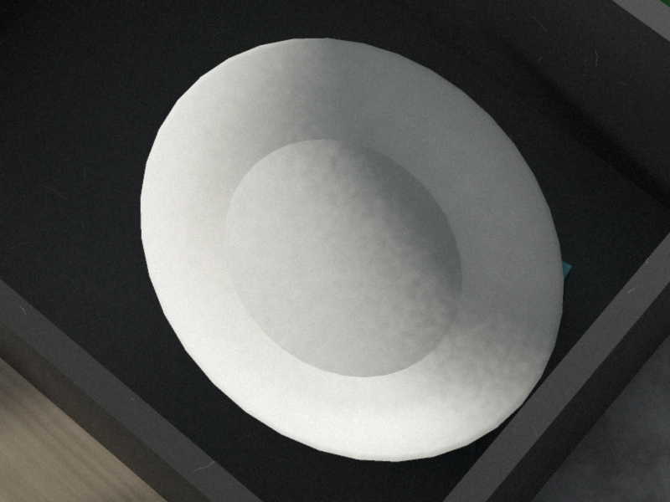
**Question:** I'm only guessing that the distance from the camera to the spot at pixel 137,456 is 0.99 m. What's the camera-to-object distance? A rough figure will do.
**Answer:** The depth is 0.84 m.

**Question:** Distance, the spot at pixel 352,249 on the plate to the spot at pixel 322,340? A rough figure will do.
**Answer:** Around 0.05 m.

